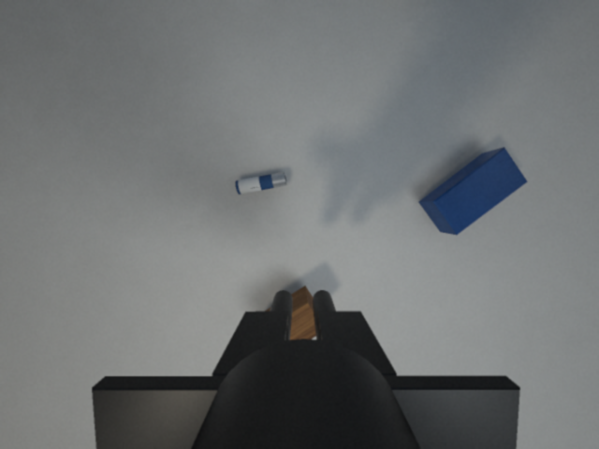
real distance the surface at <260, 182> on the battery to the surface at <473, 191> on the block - 204 mm
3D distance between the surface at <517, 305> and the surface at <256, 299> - 292 mm
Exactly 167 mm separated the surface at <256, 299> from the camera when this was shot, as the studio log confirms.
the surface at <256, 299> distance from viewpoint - 167 mm
